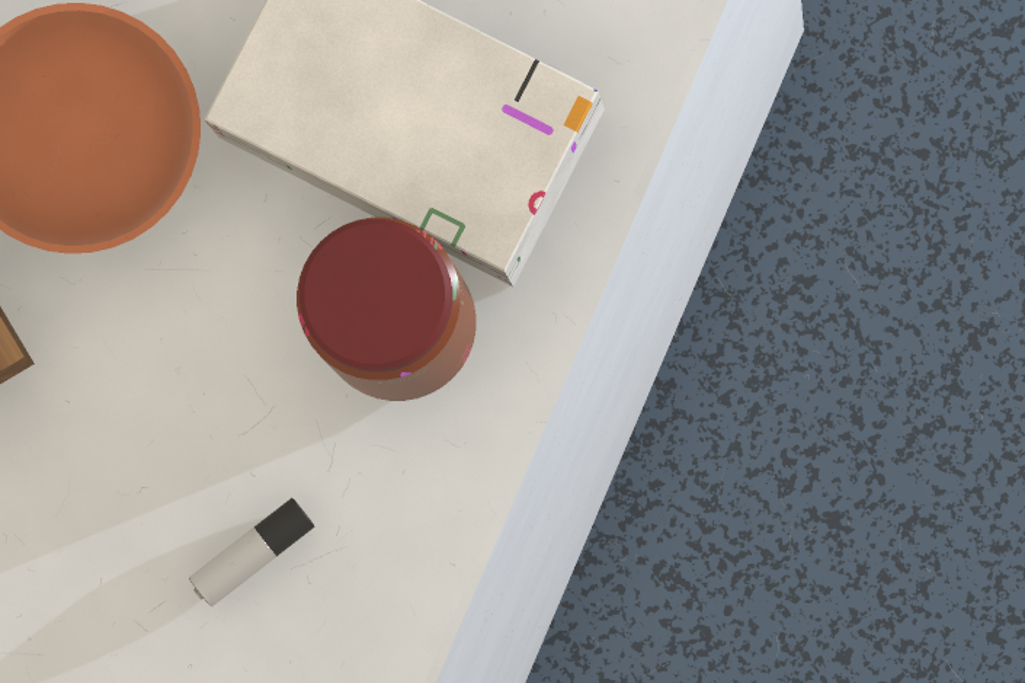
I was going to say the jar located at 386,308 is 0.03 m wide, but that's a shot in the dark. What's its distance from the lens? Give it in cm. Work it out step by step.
Actual size ~ 5.9 cm
Opposite edges: (330, 366), (444, 252)
Size in the image = sqrt((444 - 330)**2 + (366 - 252)**2) = 161 px
Focal length ~ 7200 px
Depth = focal length * actual size / size in the image = 7200 * 5.9 / 161 = 263.9 cm
